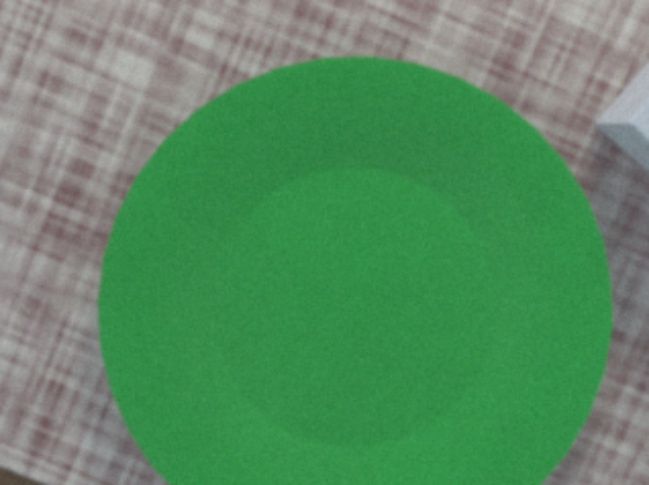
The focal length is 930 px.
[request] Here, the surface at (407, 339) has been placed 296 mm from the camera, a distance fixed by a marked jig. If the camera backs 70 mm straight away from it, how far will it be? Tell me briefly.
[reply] Going by the figure you gave, it's 366 mm.
